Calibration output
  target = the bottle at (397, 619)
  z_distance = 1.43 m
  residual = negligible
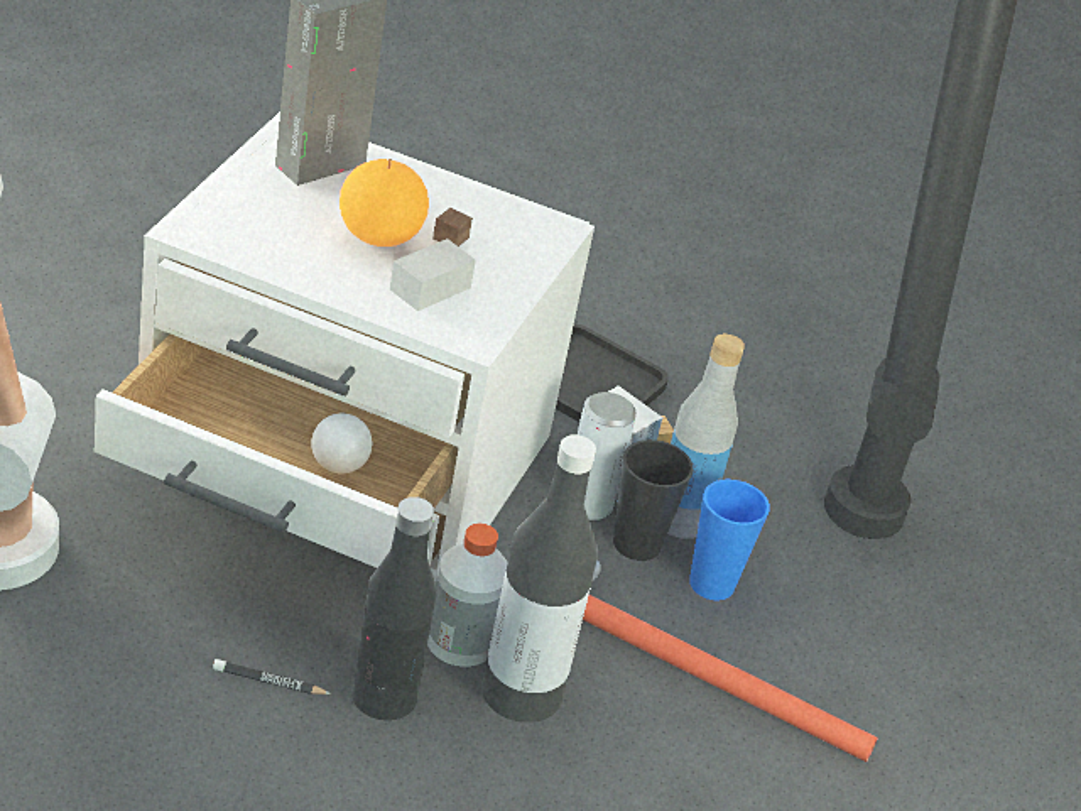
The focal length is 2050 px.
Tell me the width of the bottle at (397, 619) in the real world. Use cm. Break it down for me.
Distance from the camera = 143.0 cm (from the question)
Edges: (367, 603), (432, 614)
Size in pixels = √((432 - 367)² + (614 - 603)²) = 66 px
Actual size = distance from the camera × size in pixels / focal length = 143.0 × 66 / 2050 = 4.6 cm
